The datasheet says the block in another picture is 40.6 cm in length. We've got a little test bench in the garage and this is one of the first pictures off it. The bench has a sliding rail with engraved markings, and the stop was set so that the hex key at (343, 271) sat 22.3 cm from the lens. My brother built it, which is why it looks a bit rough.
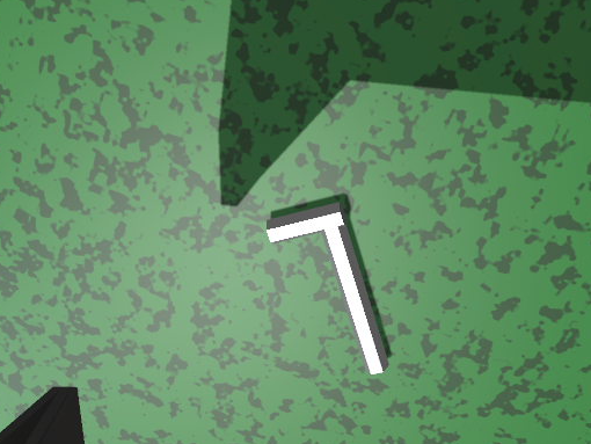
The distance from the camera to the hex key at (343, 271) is 22.3 cm.
